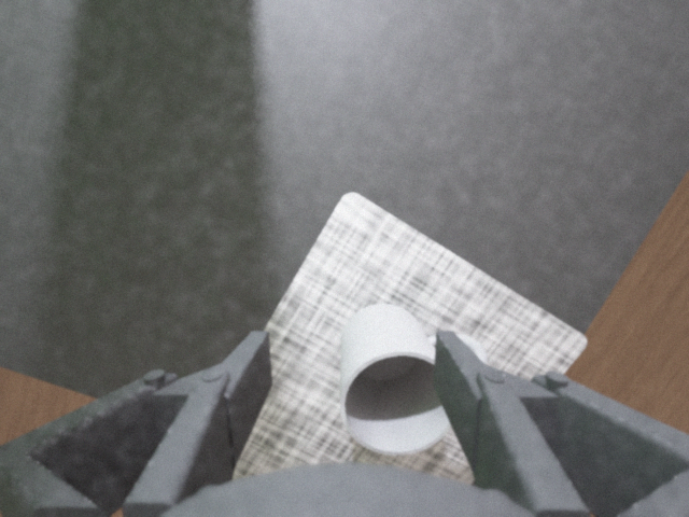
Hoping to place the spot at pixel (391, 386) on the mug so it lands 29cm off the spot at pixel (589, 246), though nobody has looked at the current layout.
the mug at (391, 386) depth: 28cm
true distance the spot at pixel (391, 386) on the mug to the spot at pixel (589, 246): 23cm
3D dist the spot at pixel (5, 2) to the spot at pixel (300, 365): 38cm
